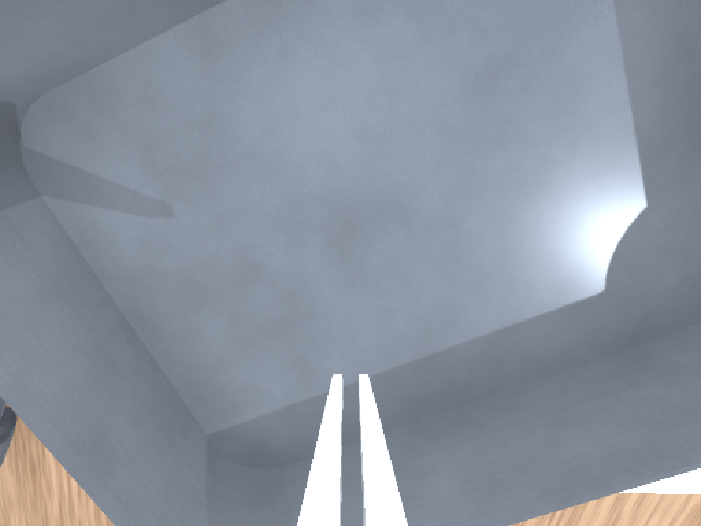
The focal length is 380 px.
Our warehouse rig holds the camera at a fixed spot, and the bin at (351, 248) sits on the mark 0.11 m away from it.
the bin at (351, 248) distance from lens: 0.11 m
